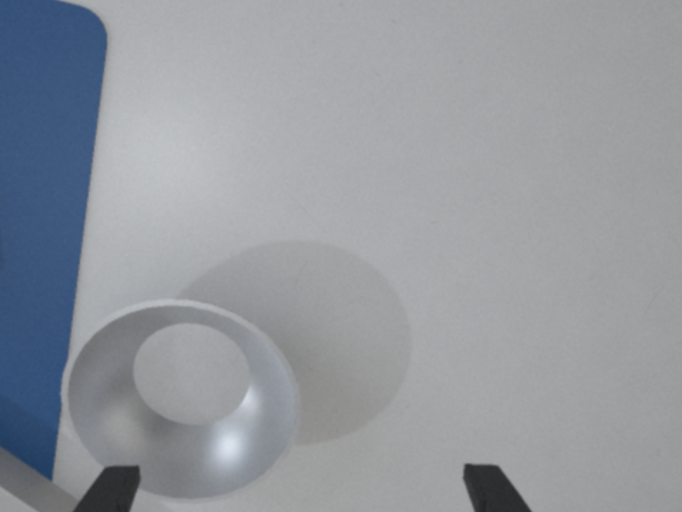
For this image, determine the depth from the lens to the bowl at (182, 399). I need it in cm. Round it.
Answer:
35 cm
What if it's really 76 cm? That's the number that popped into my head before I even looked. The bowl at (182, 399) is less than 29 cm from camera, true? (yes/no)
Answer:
no
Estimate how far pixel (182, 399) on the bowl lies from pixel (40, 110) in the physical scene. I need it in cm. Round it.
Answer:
15 cm
